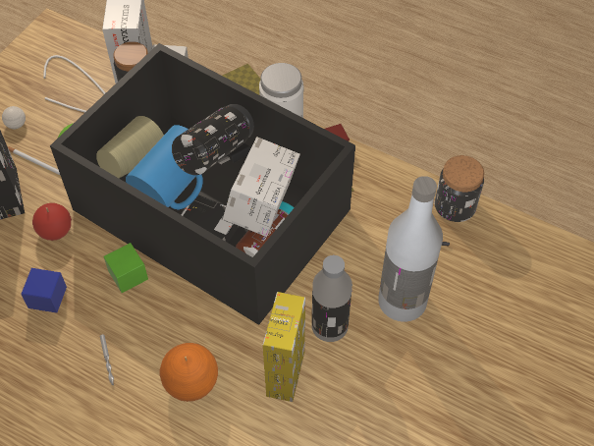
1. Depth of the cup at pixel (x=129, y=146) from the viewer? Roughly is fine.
1.4 meters
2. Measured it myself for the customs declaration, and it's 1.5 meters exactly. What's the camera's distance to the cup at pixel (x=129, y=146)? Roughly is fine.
1.5 meters
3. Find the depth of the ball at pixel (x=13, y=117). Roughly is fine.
1.6 meters
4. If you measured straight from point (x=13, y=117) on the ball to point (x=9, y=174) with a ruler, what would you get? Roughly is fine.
0.2 meters
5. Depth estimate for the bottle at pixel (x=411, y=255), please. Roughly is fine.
1.3 meters
